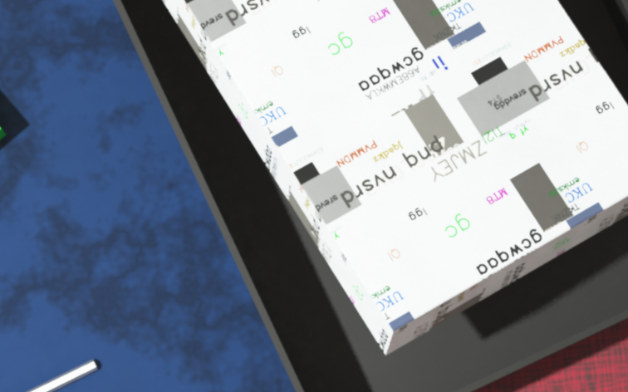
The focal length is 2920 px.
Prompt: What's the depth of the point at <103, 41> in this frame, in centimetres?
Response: 195

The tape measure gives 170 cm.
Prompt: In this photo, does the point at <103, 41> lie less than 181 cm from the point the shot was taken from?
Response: Yes

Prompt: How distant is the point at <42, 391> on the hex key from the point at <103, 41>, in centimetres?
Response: 21

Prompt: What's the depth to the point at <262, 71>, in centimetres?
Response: 158

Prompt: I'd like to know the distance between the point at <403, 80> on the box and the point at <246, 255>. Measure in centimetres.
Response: 17

